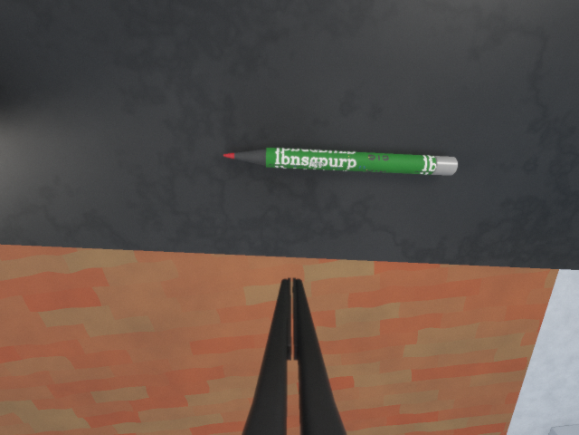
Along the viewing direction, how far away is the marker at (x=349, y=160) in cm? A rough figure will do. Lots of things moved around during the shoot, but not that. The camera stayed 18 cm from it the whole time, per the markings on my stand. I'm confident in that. 18 cm
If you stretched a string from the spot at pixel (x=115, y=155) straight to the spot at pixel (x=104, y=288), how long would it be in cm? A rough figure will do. 11 cm
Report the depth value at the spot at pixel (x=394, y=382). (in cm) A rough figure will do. 28 cm
